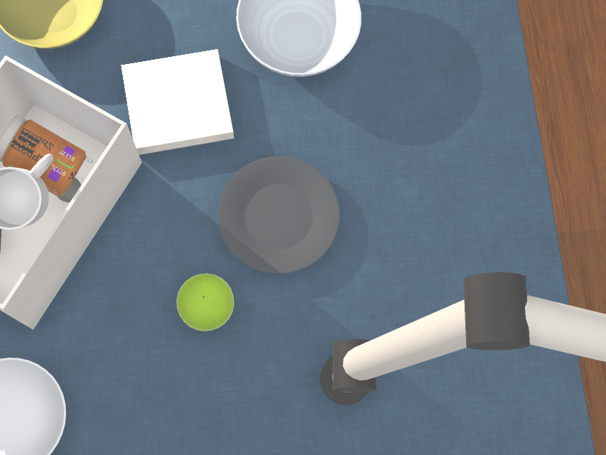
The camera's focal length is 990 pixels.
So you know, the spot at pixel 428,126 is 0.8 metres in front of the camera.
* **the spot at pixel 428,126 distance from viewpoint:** 0.8 metres
